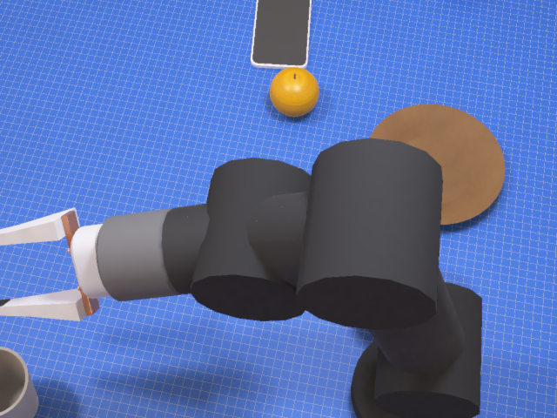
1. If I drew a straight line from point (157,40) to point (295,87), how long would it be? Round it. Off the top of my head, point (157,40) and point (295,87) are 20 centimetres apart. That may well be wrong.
Around 22 centimetres, point to point.
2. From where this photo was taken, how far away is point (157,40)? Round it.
117 centimetres from the camera.
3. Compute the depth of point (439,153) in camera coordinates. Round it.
The camera is 108 centimetres from point (439,153).
